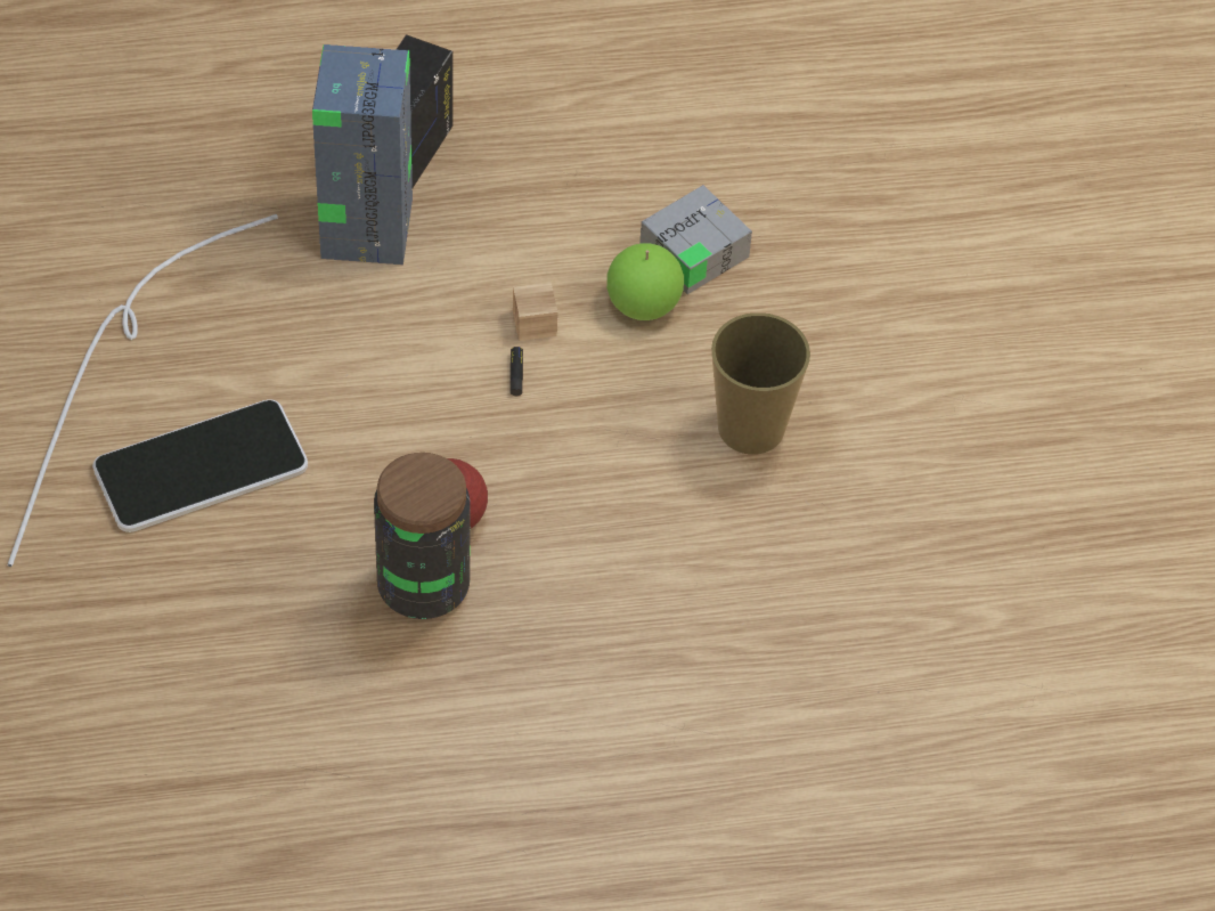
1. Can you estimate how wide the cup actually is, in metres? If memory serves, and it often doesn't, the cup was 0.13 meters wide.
roughly 0.07 meters
